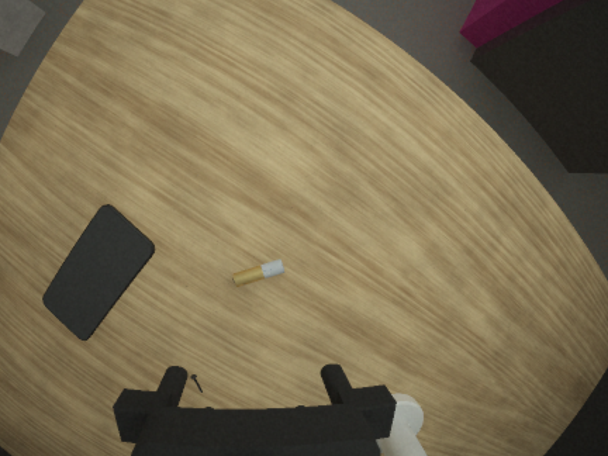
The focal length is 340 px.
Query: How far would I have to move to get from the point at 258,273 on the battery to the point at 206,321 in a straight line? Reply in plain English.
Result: My estimate is 8.1 cm.
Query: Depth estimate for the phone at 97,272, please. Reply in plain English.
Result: I'd estimate 30.5 cm.
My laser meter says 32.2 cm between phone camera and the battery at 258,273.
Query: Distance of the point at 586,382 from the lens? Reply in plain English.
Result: The depth is 45.5 cm.
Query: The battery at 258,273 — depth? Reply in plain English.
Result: 32.2 cm from the camera.
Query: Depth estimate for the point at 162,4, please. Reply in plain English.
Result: That's 28.3 cm.
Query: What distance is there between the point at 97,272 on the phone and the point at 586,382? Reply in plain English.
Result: It comes to 83.1 cm.
